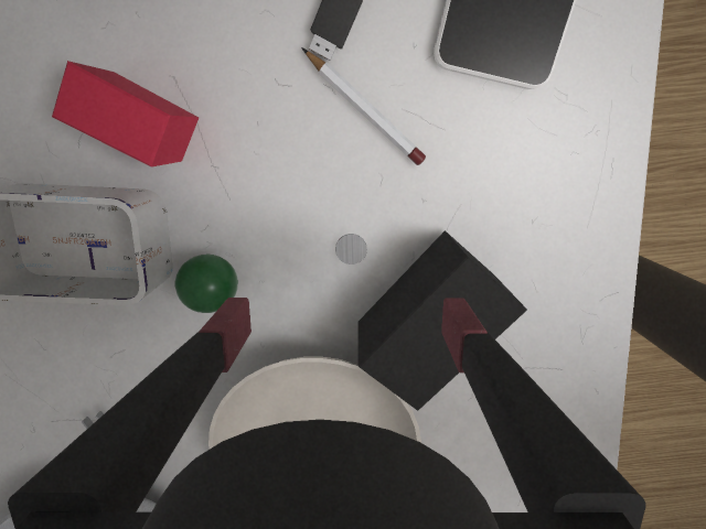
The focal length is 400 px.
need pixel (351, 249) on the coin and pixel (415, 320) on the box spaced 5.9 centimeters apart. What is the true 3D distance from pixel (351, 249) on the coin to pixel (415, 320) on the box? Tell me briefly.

Roughly 7.6 centimeters in a straight line.

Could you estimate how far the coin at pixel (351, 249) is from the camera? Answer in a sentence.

The depth is 28.6 centimeters.

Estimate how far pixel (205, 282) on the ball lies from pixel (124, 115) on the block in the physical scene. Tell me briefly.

Roughly 10.3 centimeters.

